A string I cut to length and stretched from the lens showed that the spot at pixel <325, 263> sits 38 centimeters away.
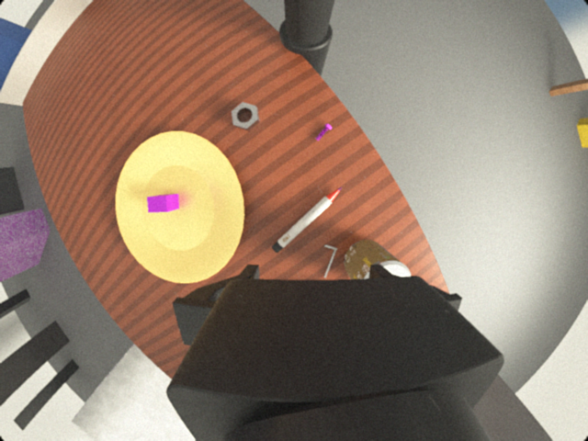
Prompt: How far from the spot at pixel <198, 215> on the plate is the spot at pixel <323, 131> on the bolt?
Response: Straight line: 24.6 centimeters.

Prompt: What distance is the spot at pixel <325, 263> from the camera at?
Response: 38 centimeters.

